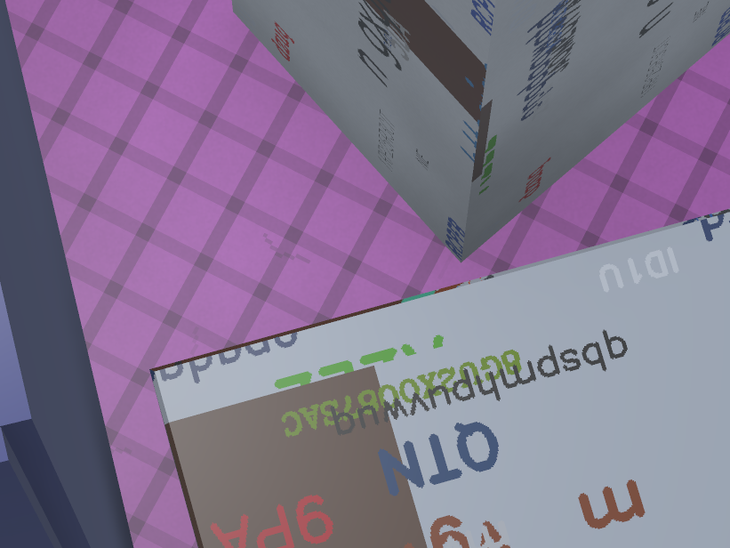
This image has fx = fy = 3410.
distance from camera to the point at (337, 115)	661 mm.
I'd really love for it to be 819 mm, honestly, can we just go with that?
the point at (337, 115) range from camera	661 mm.
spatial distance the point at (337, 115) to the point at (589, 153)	50 mm.
